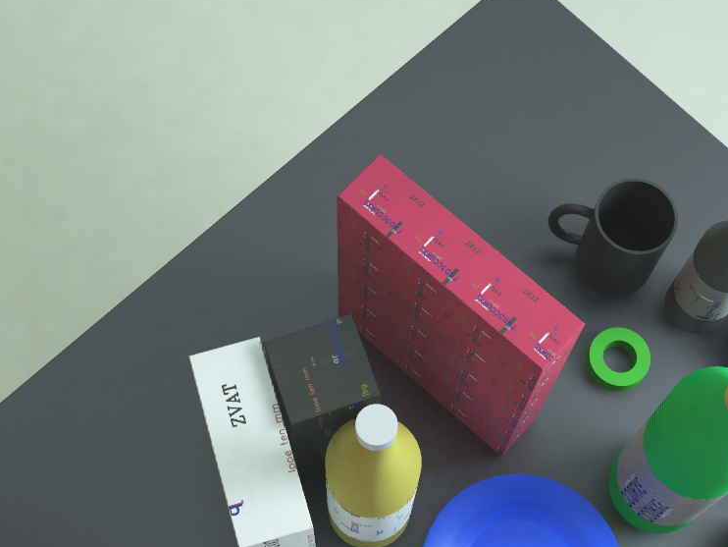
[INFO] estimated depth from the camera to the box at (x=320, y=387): 41 inches
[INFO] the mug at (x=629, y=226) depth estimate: 52 inches
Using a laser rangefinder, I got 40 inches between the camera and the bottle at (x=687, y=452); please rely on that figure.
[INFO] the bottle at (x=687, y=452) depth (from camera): 40 inches
